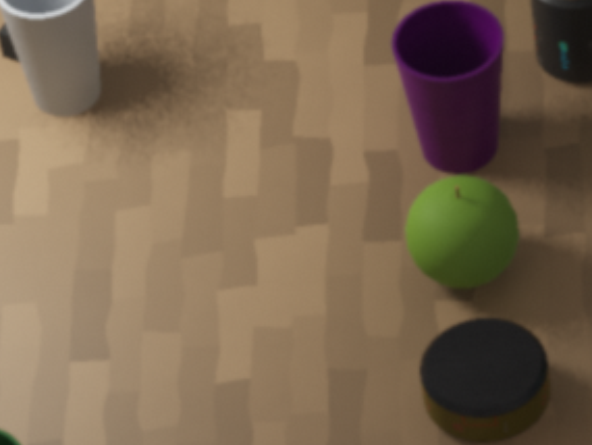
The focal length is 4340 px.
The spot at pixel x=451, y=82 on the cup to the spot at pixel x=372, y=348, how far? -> About 19cm.
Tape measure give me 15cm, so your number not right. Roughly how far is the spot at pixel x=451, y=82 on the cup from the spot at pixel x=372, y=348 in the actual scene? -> 15cm.
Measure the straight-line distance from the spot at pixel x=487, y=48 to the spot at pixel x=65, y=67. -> About 24cm.
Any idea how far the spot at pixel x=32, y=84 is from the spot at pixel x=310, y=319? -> About 23cm.
